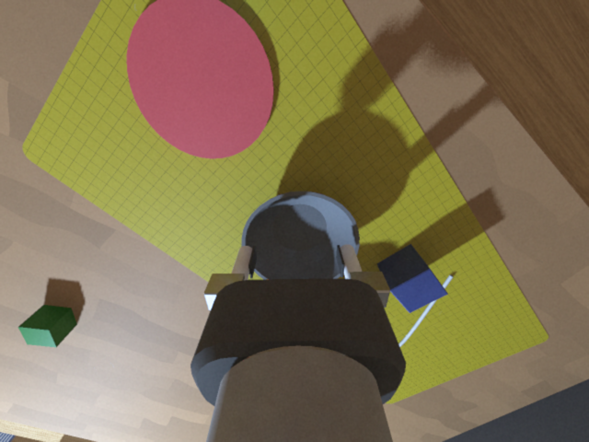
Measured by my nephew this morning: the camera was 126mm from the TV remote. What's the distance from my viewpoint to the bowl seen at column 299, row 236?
Around 234mm.
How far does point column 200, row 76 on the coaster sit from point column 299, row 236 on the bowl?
approx 152mm
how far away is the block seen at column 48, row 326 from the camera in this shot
261mm from the camera.
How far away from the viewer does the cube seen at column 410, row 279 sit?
Roughly 216mm from the viewpoint.
